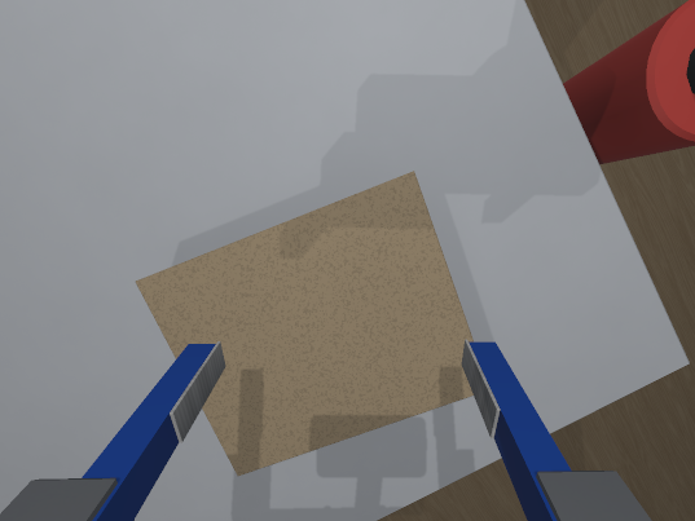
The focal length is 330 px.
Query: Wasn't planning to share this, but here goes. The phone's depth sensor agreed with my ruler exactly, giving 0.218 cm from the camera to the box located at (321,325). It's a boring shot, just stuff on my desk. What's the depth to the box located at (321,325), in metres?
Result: Roughly 0.218 m. The 0.218 cm figure must have the wrong number or unit.
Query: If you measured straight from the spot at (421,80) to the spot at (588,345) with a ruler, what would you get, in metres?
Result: 0.236 m
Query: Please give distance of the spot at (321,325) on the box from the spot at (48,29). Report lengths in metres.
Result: 0.268 m
